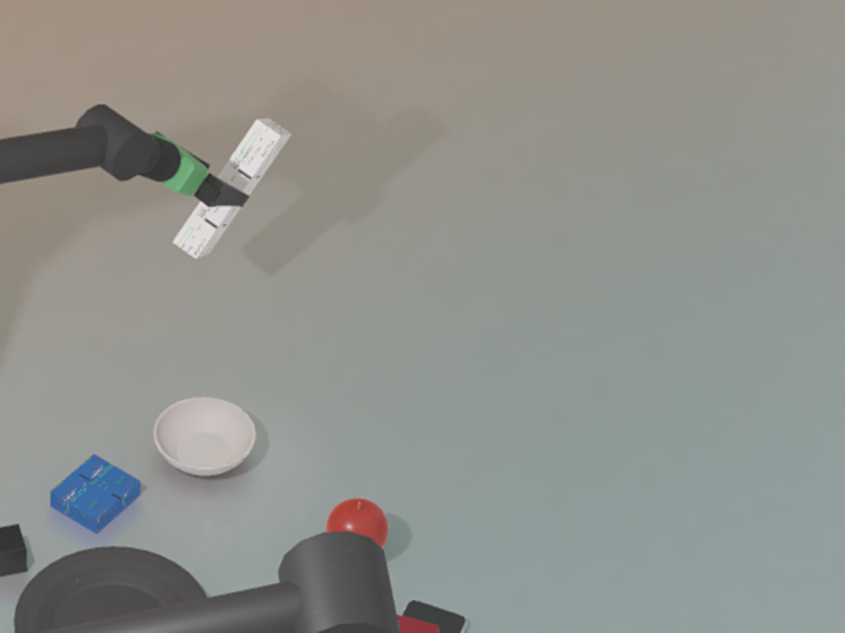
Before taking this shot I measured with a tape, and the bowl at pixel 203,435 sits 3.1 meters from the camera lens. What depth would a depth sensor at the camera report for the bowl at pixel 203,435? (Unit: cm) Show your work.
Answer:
Distance: about 310.0 cm (given)
There's nothing to calculate: the depth is 310.0 cm.
